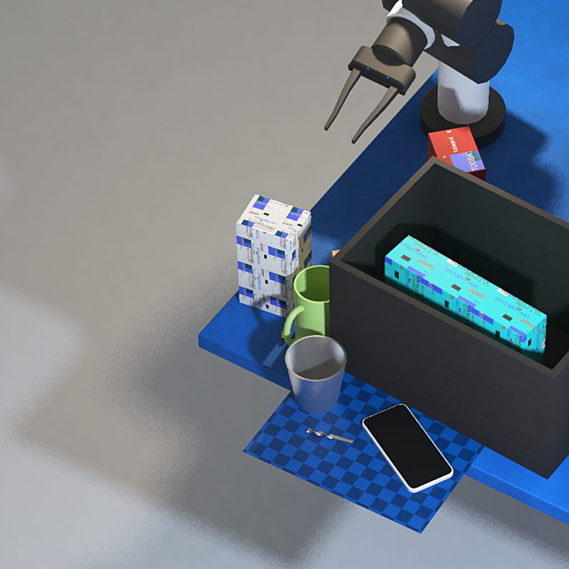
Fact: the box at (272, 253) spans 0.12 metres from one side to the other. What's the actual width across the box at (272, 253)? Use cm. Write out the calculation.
True size = 12.0 cm (from the question)
Answer: 12.0 cm
